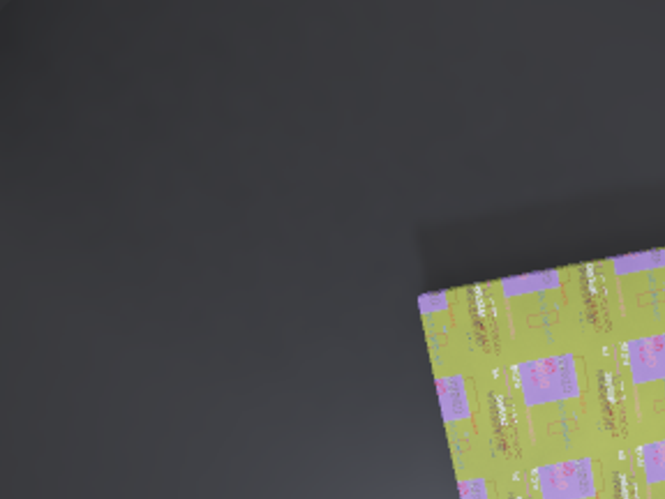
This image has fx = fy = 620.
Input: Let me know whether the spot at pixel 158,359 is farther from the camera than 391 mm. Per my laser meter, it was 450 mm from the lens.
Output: yes
